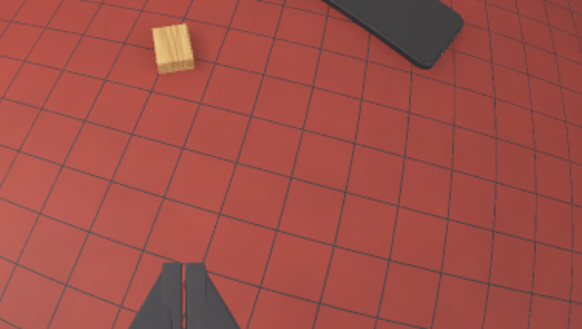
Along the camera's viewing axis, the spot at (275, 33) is 0.331 m out.
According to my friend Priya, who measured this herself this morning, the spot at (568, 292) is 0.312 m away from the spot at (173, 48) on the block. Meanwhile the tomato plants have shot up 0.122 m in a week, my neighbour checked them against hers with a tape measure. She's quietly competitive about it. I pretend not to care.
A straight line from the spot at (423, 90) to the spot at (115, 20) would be 0.231 m long.
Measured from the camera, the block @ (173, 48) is 0.299 m away.
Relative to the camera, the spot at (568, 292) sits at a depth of 0.275 m.
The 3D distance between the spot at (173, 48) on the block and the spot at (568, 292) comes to 0.312 m.
